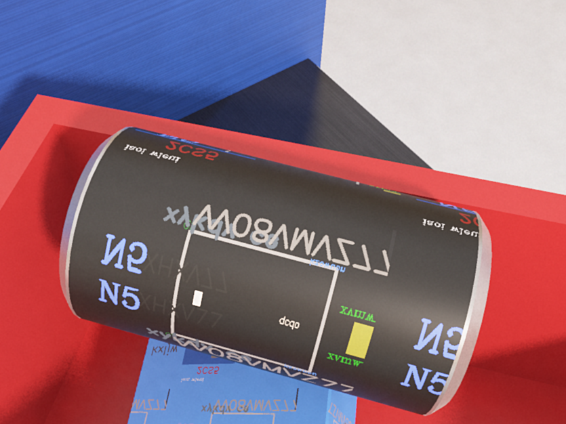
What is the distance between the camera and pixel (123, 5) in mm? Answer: approximately 343 mm
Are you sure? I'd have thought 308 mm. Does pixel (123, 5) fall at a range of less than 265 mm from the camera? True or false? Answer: false
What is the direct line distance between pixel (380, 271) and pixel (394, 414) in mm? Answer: approximately 149 mm
